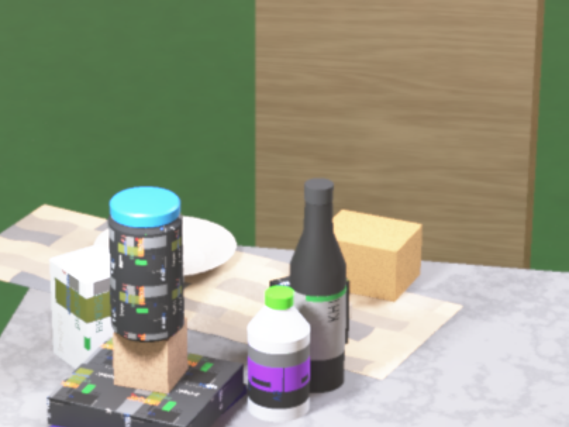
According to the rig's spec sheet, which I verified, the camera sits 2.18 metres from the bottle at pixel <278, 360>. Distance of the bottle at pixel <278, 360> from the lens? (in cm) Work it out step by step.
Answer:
Distance from the camera ≈ 218.0 cm, as given
So the depth is 218.0 cm.
